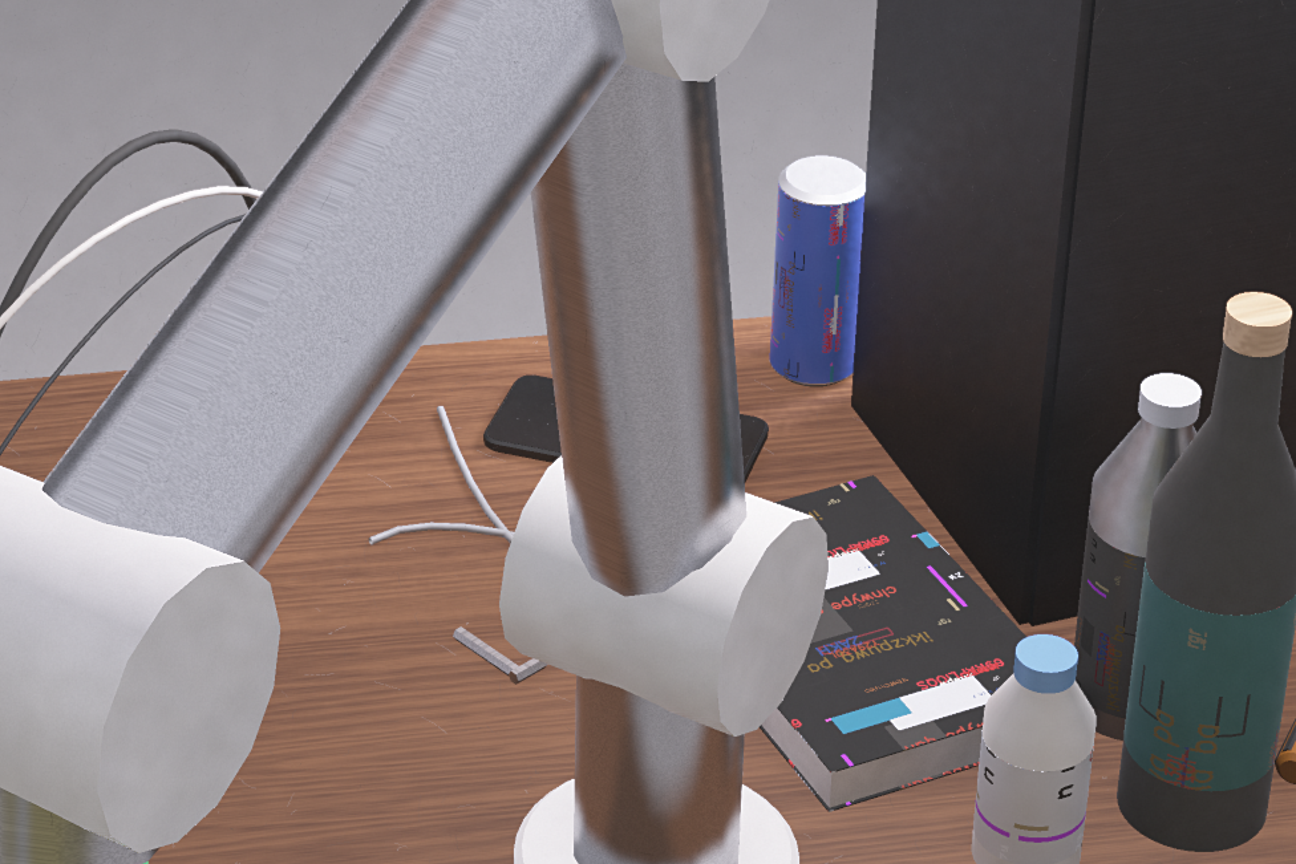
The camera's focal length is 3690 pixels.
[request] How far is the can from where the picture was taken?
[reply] The can sits about 2.16 meters away.
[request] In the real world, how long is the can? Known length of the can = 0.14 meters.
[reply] It's 0.14 meters, as stated.
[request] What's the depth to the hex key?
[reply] The depth is 1.99 meters.
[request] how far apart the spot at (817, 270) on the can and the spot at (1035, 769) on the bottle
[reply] 0.45 meters
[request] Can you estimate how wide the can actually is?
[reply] 0.05 meters
